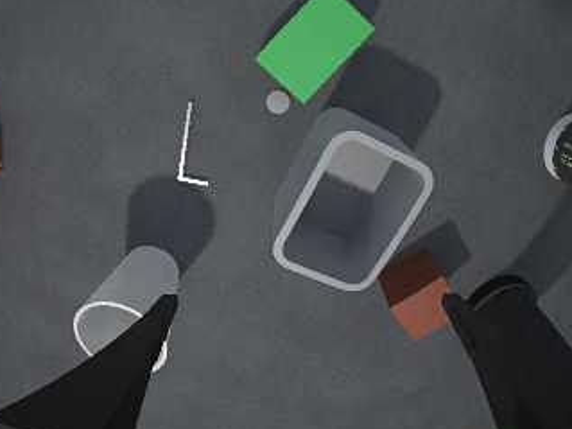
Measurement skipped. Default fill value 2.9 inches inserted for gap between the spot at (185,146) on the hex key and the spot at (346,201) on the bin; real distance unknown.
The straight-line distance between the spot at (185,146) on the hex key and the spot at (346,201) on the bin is 5.6 inches.
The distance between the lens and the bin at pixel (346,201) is 13.7 inches.
